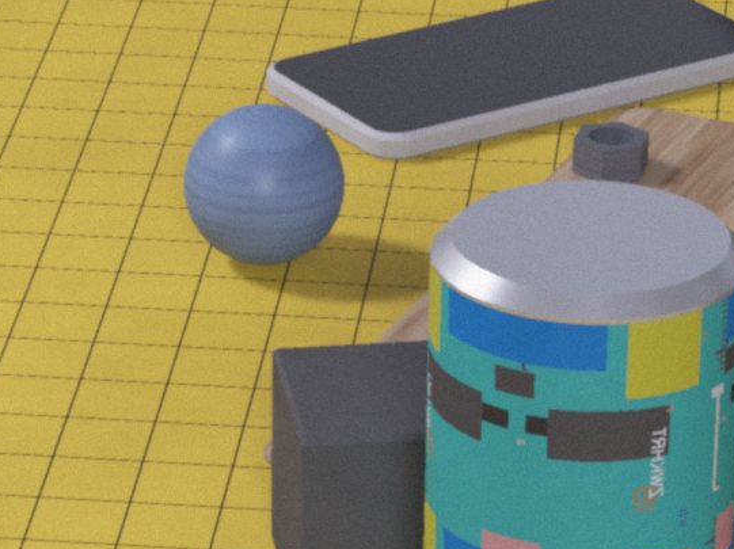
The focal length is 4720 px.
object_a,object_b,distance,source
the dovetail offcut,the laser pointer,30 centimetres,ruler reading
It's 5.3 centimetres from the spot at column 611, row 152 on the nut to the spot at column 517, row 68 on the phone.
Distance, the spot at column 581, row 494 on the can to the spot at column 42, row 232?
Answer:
25.6 centimetres.
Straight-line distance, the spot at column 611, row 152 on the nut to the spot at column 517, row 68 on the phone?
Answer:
5.3 centimetres.
